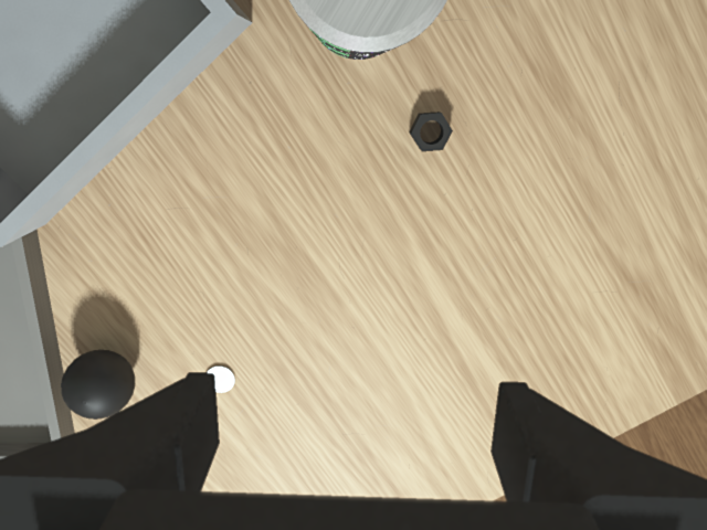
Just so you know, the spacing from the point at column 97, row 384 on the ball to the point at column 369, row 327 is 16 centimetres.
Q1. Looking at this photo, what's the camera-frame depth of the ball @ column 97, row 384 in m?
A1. ~0.325 m.

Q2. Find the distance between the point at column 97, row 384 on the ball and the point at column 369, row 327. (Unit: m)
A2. 0.16 m.

